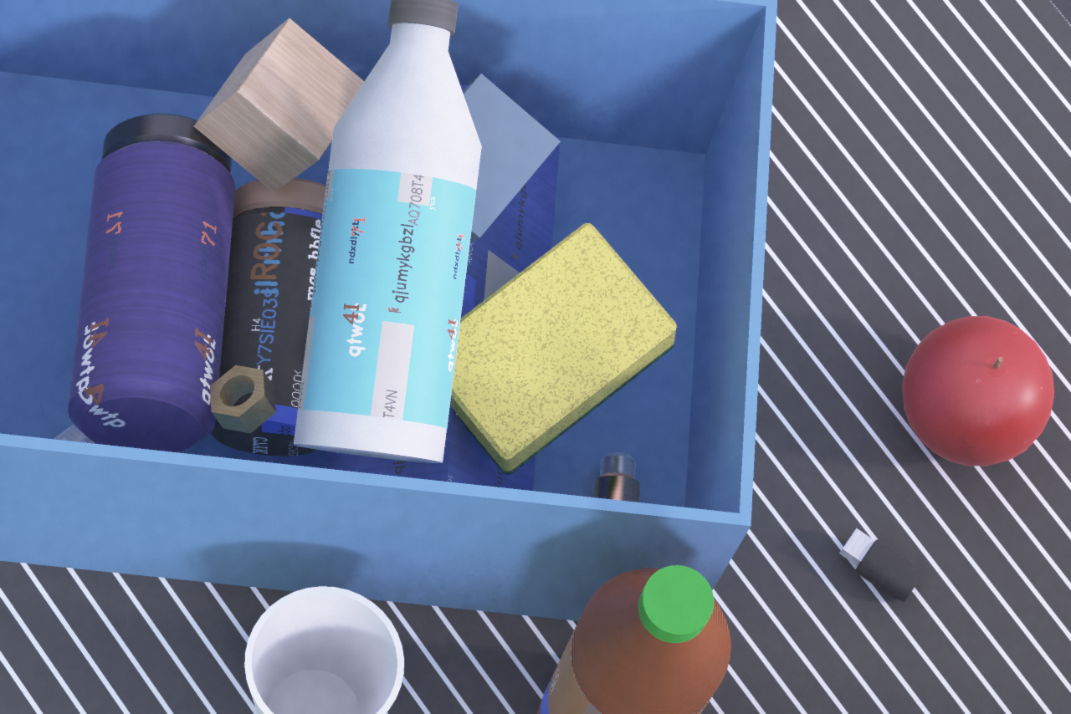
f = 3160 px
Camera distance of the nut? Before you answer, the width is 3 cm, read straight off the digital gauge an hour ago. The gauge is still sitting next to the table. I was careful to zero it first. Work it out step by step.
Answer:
Real span = 3.0 cm (from the question)
Opposite edges: (217, 419), (268, 378)
Span in pixels = √((268 - 217)² + (419 - 378)²) = 65 px
Depth = focal length × real span / span in pixels = 3160 × 3.0 / 65 = 145.8 cm
